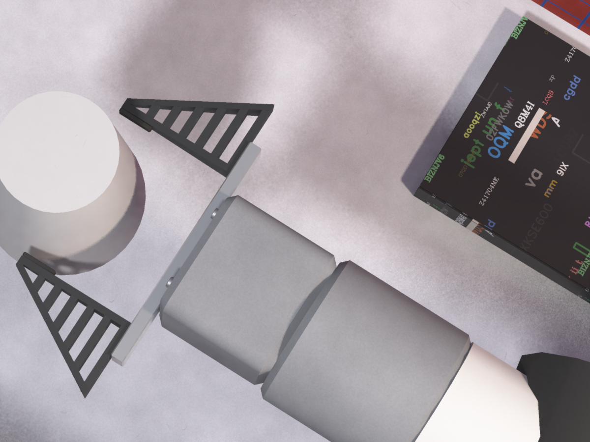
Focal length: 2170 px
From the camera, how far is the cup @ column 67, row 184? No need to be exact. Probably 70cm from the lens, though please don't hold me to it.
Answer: Roughly 86cm
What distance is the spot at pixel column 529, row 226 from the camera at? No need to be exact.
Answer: Roughly 122cm
